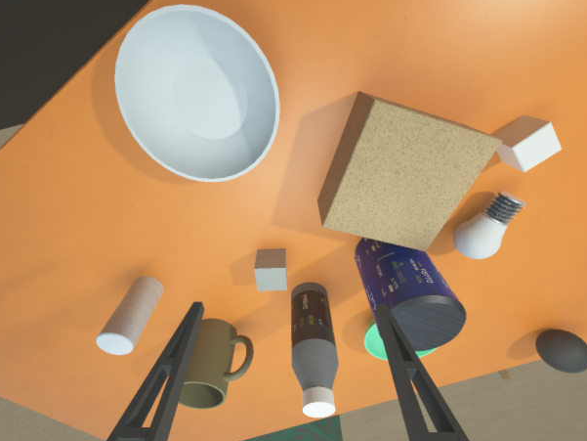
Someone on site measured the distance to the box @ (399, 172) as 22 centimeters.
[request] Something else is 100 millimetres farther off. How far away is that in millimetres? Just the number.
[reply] 320
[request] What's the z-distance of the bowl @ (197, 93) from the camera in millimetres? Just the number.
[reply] 231
